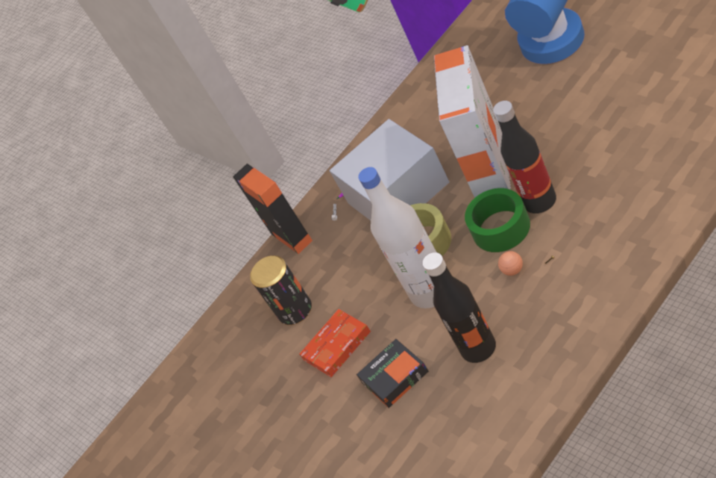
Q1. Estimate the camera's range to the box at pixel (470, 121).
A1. 195 cm.

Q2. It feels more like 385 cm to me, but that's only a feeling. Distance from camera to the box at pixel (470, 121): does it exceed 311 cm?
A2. No.

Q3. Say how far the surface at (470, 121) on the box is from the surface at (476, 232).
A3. 19 cm.

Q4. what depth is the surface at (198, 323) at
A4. 218 cm.

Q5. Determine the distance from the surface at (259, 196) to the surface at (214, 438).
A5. 42 cm.

